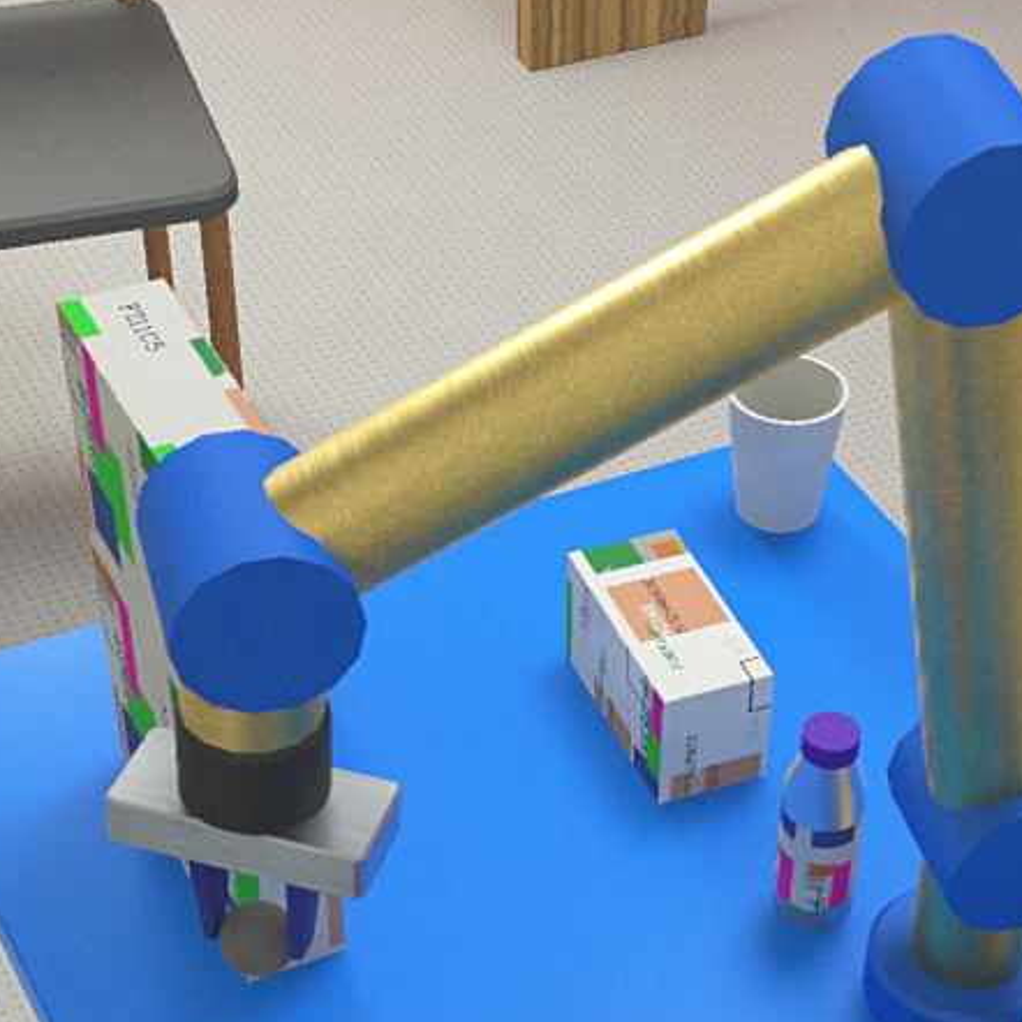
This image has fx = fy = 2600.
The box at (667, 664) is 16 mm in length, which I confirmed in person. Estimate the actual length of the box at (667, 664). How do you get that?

16 mm can't be right, so I'll go by the picture.
Depth ≈ 147.4 cm
Edge pixels: (597, 547), (740, 779)
Apparent span = sqrt((740 - 597)^2 + (779 - 547)^2) = 273 px
Real span = depth * apparent span / focal length = 147.4 * 273 / 2600 = 15.5 cm
